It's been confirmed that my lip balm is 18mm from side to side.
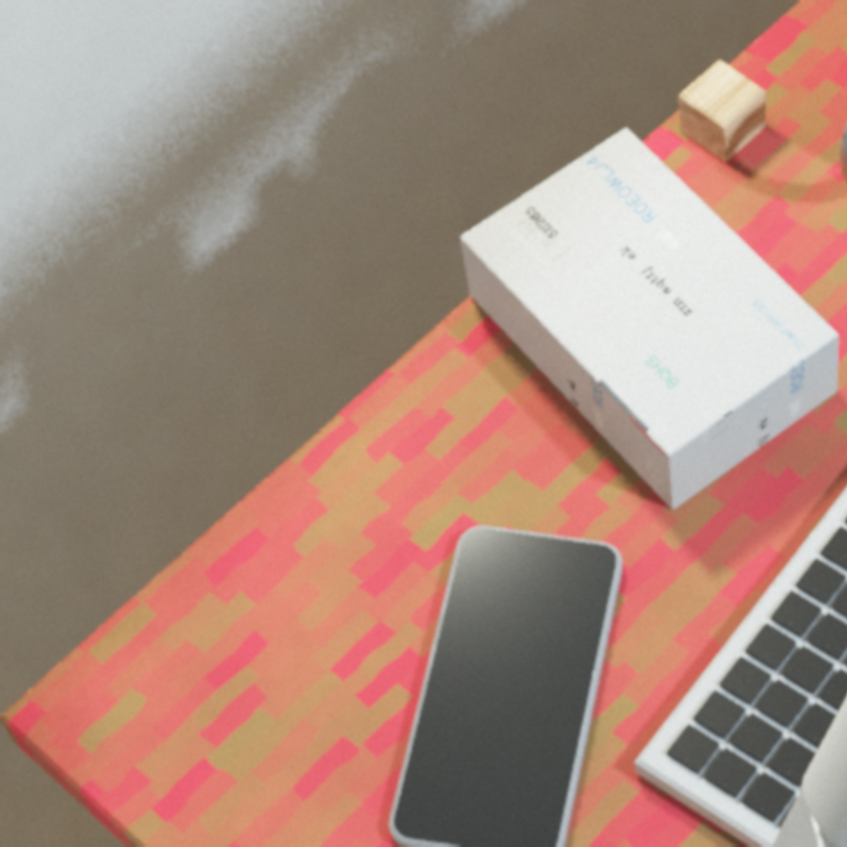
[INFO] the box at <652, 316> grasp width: 105mm
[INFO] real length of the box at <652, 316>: 158mm
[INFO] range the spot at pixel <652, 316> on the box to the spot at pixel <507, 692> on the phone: 179mm
